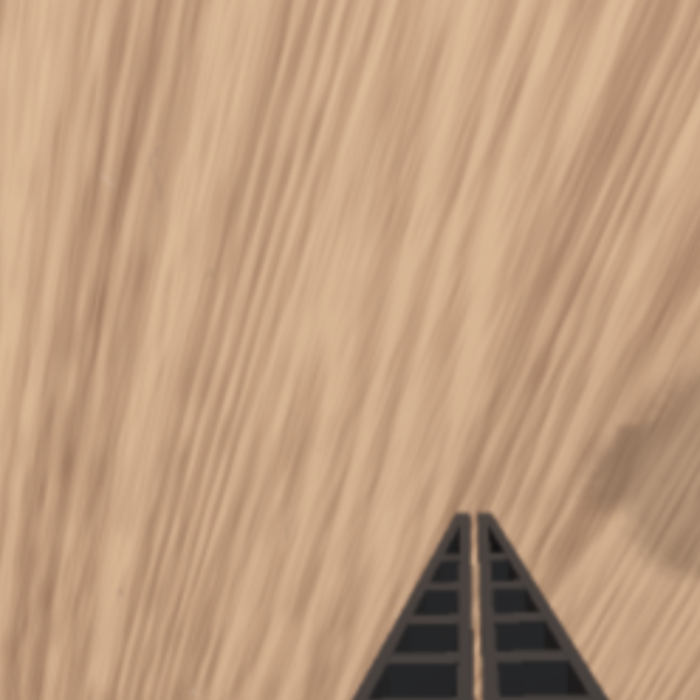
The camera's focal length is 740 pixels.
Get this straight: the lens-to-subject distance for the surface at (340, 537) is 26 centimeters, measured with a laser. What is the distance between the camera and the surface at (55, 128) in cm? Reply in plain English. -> The depth of the surface at (55, 128) is 23.8 centimeters.
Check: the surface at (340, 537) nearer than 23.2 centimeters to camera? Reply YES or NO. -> NO
